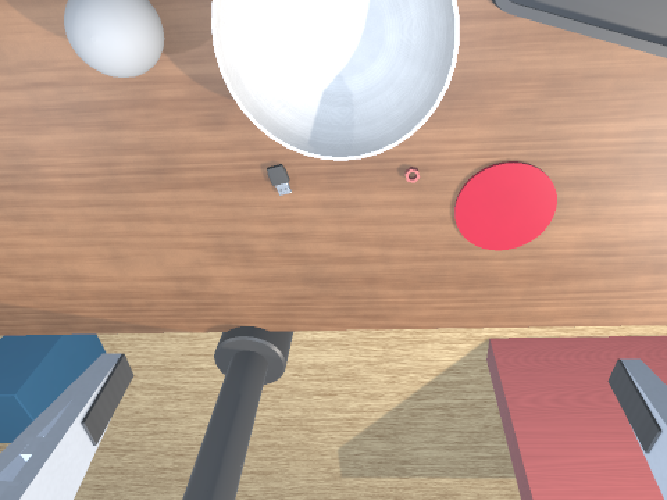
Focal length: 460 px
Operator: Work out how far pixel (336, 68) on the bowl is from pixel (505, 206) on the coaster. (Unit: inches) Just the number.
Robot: 8.2
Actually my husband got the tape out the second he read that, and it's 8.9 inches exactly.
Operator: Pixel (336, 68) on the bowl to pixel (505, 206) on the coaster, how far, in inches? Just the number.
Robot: 8.9
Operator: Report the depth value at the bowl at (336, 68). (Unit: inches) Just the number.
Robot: 16.7
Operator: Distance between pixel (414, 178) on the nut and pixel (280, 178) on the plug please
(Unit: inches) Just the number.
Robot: 5.6
